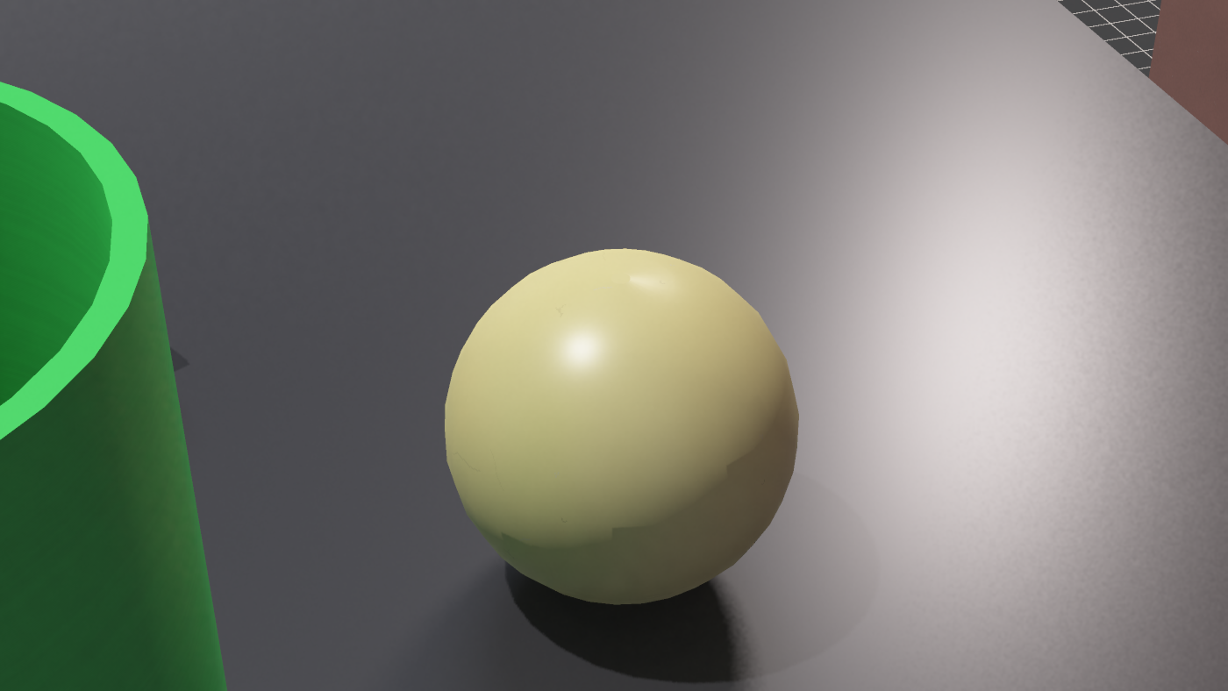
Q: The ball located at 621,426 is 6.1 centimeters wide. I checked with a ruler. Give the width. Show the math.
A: Physical size: about 6.1 cm, as given
So the width is 6.1 cm.
